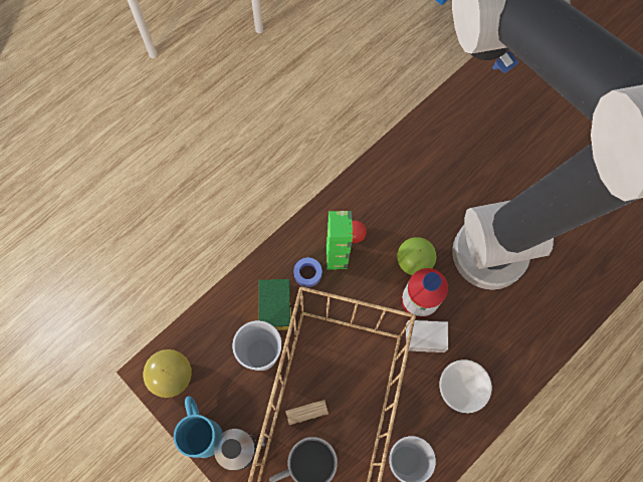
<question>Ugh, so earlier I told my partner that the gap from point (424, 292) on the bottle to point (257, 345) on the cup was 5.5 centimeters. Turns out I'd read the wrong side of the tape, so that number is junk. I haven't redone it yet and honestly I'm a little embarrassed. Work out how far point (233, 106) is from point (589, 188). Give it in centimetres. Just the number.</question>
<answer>170.2</answer>
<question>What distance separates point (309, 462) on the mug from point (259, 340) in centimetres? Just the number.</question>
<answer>23.1</answer>
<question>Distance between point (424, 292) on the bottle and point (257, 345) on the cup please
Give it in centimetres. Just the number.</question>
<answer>32.1</answer>
